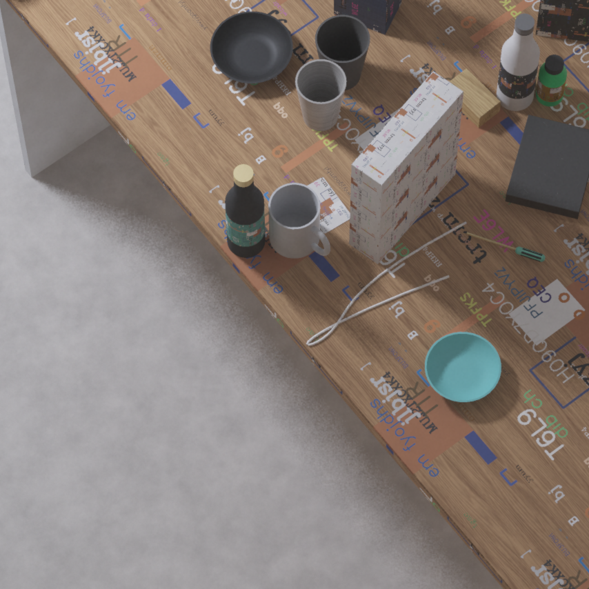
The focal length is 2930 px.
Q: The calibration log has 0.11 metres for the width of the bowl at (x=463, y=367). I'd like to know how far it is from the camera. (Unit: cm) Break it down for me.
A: Actual span ≈ 11.0 cm (as stated)
Edges: (425, 366), (501, 366)
Apparent span = 501 - 425 = 76 px
Depth = focal length × actual span / apparent span = 2930 × 11.0 / 76 = 424.1 cm
